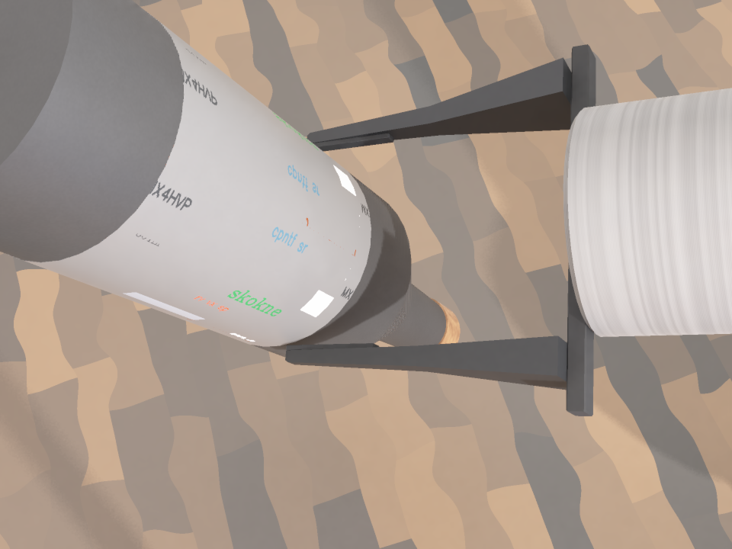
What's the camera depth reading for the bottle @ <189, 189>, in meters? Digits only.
0.244
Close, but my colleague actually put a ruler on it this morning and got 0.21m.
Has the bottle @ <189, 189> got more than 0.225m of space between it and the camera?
no
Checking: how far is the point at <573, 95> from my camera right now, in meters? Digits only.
0.263
